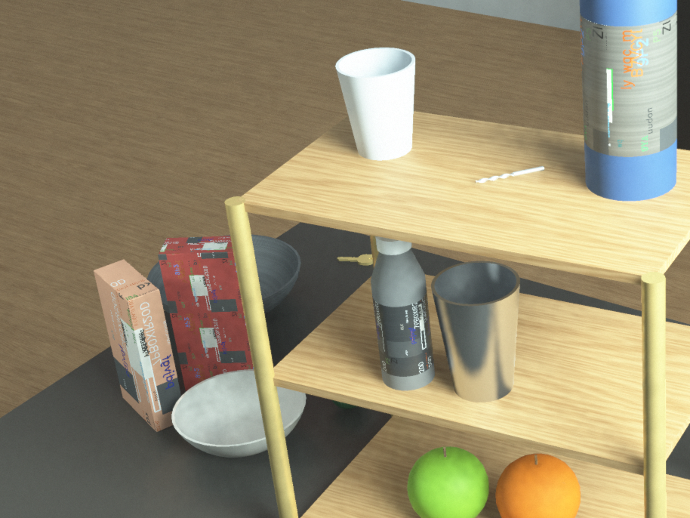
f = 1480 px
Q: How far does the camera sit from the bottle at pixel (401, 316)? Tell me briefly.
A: Depth: 127 cm.
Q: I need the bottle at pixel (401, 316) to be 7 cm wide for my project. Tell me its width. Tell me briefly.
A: Maybe 5 cm.
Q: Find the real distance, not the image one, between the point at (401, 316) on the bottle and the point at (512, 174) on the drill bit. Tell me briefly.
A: Looks like 16 cm.
